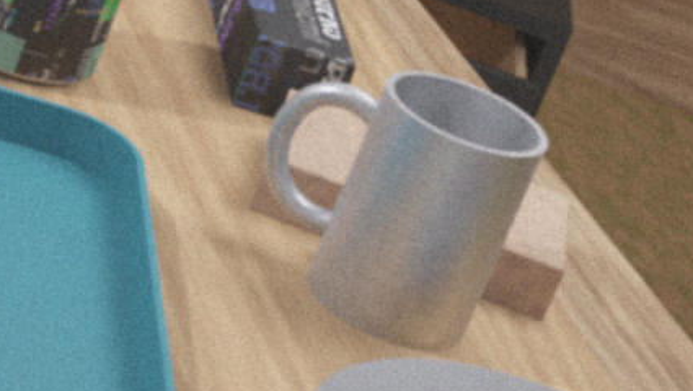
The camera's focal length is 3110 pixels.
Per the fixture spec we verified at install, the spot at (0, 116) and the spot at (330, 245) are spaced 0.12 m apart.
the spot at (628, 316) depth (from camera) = 1.12 m
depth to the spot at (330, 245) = 1.03 m
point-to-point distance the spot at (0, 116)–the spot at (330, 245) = 0.12 m
